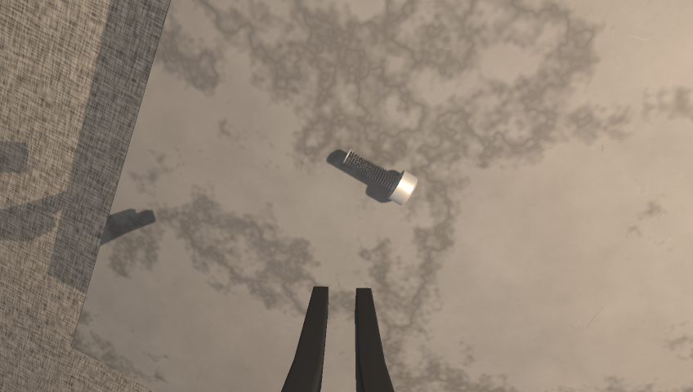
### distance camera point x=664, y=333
33 cm

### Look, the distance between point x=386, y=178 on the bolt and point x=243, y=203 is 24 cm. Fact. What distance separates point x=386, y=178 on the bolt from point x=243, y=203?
24 cm

